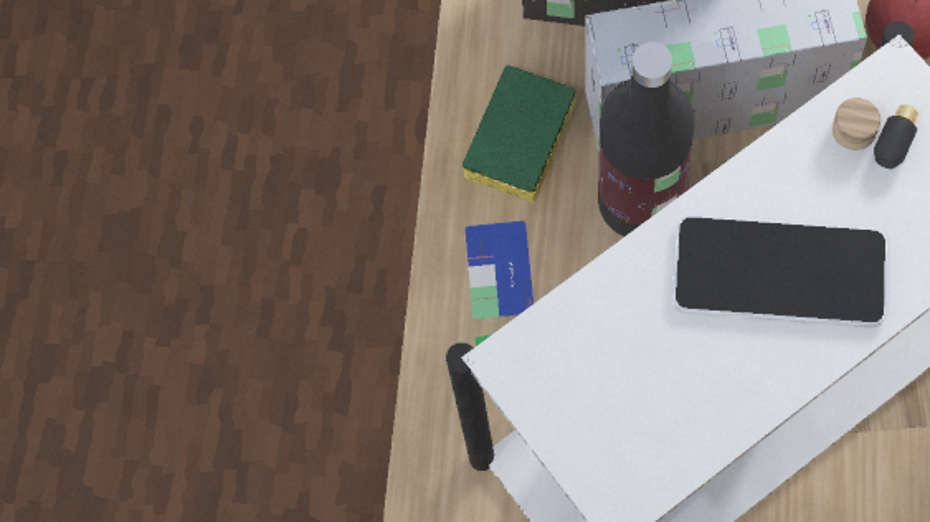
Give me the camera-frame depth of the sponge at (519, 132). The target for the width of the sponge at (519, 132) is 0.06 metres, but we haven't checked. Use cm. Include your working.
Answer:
Physical span ~ 7.1 cm
Edges: (483, 117), (556, 148)
Apparent span = sqrt((556 - 483)**2 + (148 - 117)**2) = 79 px
Focal length ~ 1960 px
Distance = focal length * physical span / apparent span = 1960 * 7.1 / 79 = 176.2 cm
